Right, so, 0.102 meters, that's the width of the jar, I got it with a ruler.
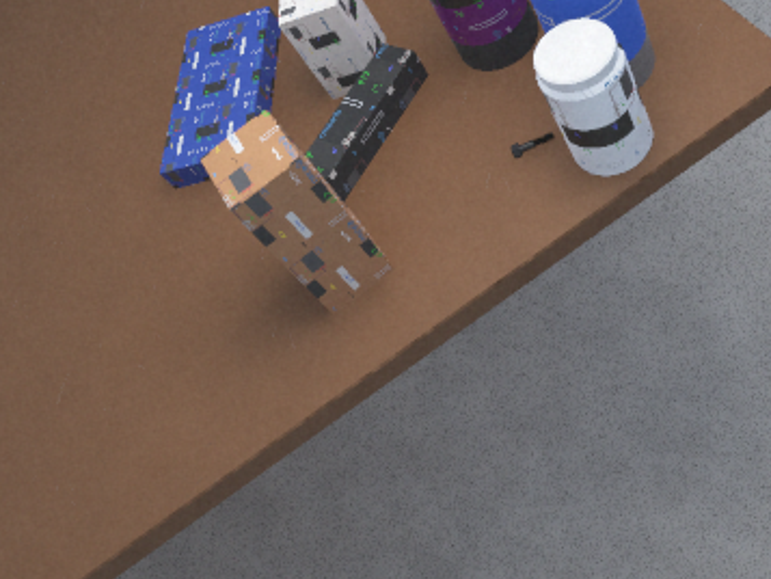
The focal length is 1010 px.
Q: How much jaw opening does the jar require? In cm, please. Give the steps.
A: Actual size = 10.2 cm (as stated)
Answer: 10.2 cm
